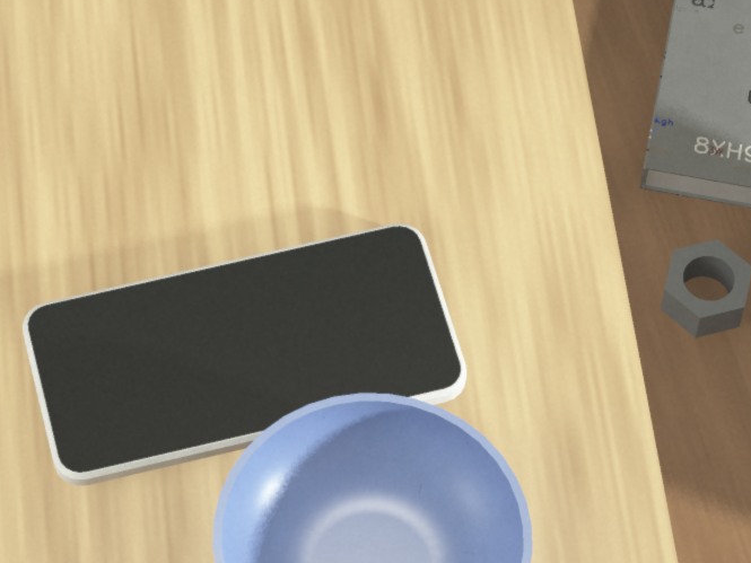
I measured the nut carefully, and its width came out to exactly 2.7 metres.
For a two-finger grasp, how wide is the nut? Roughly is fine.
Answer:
Roughly 0.04 metres. The 2.7 metres figure must have the wrong number or unit.
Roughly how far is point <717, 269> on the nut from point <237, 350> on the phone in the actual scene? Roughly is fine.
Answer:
About 0.43 metres
